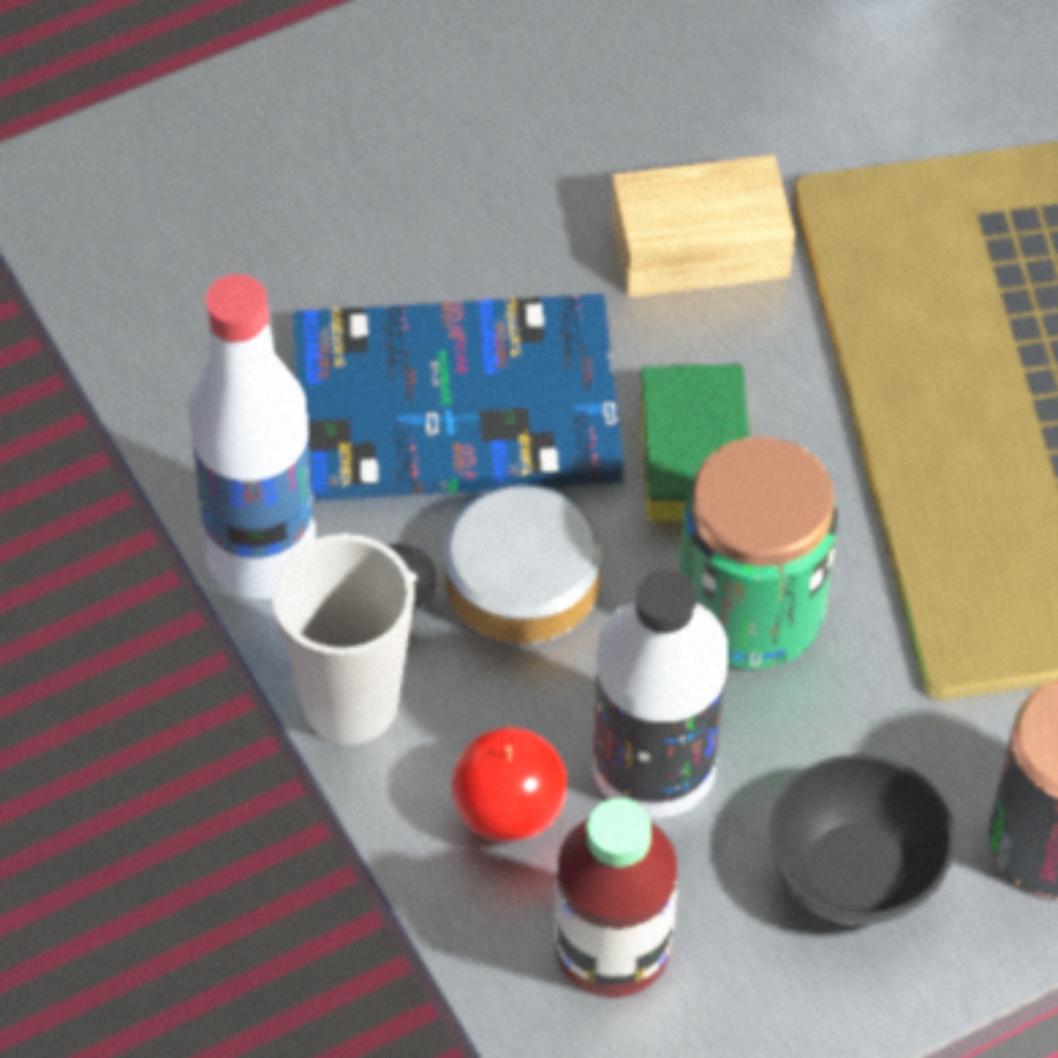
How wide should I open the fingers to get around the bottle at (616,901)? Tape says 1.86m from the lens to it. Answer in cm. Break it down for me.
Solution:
Distance = 186.0 cm (as stated)
Edges: (556, 898), (673, 898)
Size in pixels = 673 - 556 = 117 px
Focal length ≈ 3750 px
Actual size = distance × size in pixels / focal length = 186.0 × 117 / 3750 = 5.8 cm
